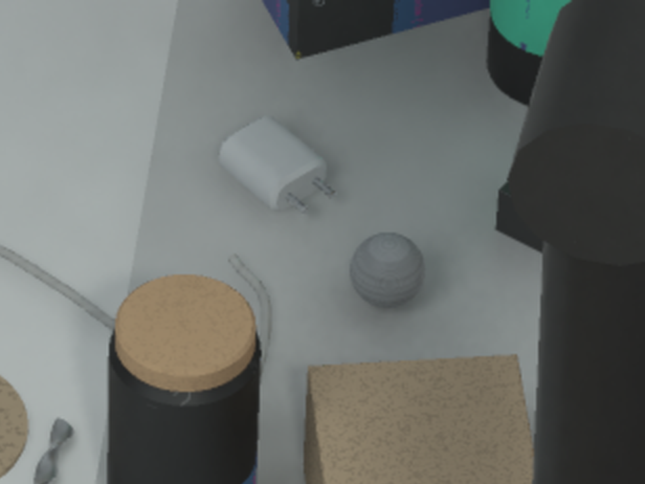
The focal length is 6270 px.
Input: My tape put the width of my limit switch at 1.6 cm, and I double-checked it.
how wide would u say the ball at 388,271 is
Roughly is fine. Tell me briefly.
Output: I'd say 4 cm.
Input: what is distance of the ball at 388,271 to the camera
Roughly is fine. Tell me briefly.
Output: 328 cm.
